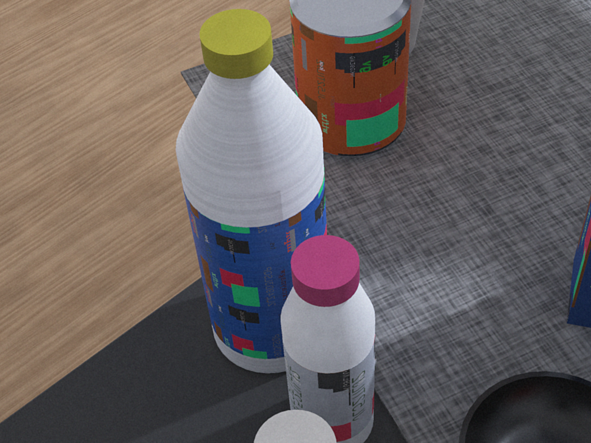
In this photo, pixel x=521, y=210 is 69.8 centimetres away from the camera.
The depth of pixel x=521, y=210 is 69.8 centimetres.
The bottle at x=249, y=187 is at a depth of 49.3 centimetres.
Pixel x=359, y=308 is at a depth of 50 centimetres.
